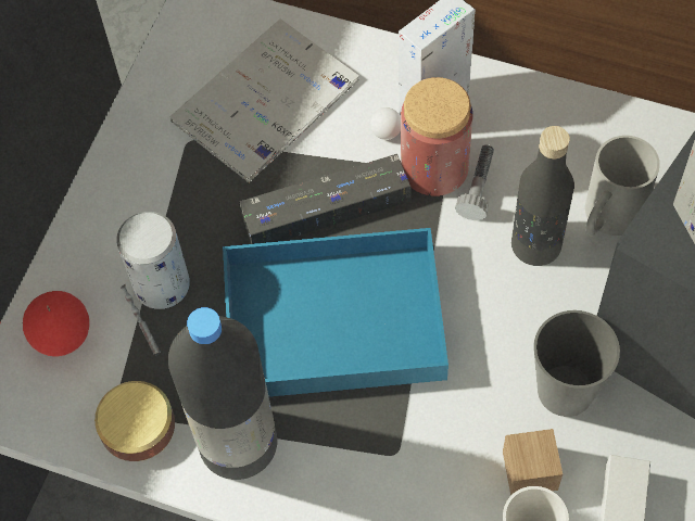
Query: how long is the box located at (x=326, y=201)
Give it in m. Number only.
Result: 0.2
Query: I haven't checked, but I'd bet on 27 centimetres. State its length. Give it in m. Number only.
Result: 0.2
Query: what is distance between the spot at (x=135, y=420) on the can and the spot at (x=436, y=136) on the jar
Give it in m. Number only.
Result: 0.46
